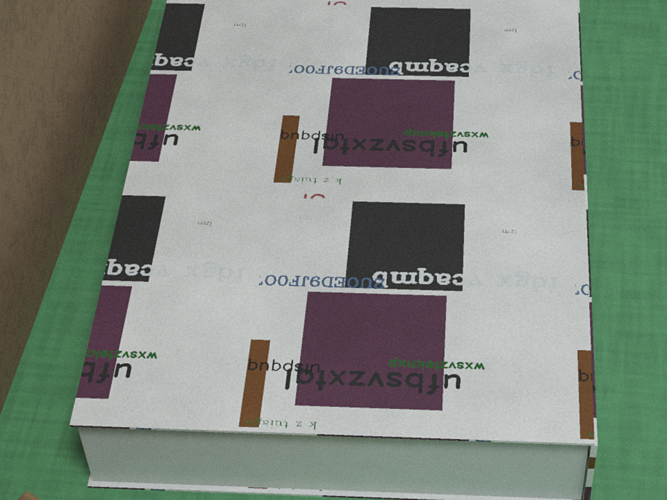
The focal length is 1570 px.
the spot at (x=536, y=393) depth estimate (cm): 49.4
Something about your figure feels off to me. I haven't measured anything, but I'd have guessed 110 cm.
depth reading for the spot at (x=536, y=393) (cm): 49.4
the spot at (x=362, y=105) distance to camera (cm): 58.5
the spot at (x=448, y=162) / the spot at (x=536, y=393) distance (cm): 10.6
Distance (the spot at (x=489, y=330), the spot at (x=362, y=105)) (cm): 11.6
